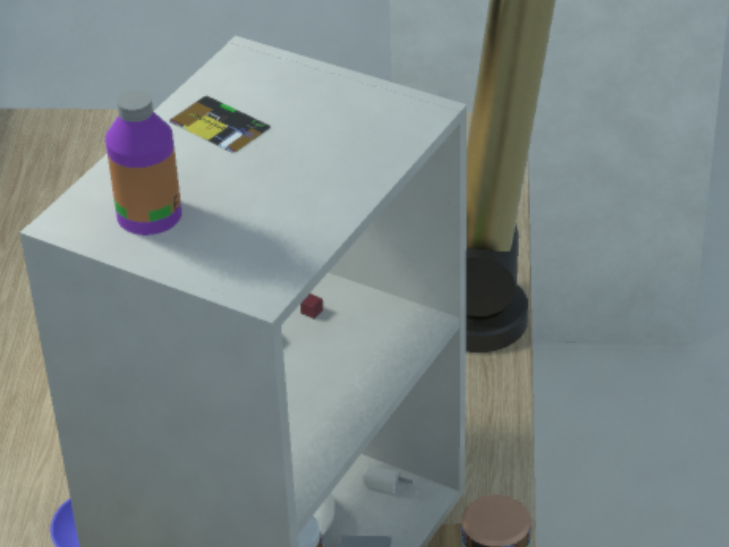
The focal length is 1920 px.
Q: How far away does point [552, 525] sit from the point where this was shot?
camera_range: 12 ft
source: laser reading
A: 12 ft
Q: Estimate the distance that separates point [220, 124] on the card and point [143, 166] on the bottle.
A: 0.7 ft
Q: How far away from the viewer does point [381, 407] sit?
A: 7.3 ft
